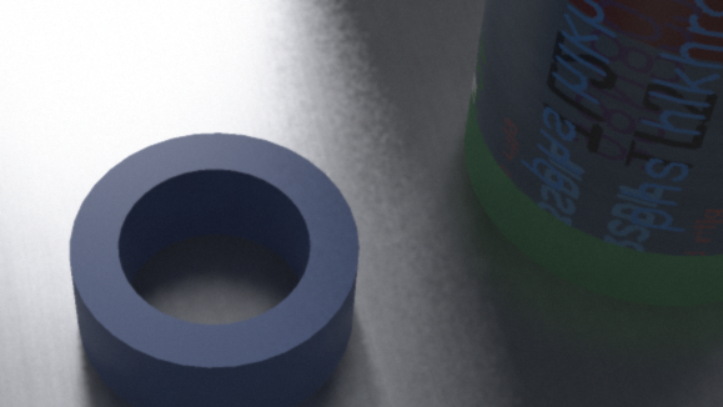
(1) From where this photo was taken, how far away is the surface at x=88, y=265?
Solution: About 0.29 m
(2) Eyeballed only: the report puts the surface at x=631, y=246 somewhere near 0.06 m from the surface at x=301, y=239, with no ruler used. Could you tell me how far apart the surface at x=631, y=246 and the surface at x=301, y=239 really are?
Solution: About 0.055 m
